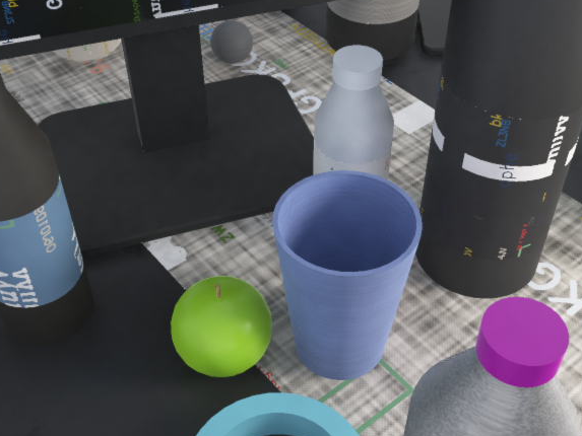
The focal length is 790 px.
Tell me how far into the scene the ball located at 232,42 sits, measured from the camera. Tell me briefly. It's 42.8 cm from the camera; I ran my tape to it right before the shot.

In camera coordinates, the ball located at 232,42 has a depth of 42.8 cm.

